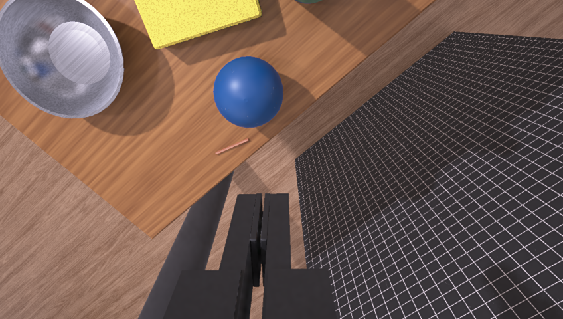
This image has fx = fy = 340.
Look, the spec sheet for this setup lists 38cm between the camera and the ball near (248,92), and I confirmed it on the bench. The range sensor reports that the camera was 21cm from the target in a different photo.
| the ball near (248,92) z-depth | 38cm |
